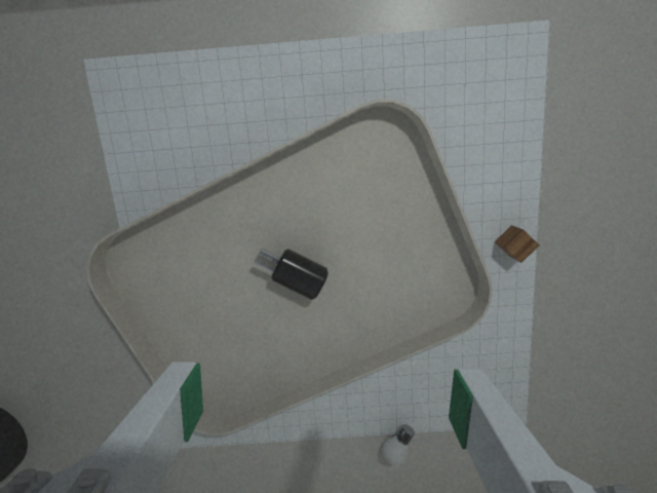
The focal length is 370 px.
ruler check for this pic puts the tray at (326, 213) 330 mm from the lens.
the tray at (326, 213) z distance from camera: 330 mm.
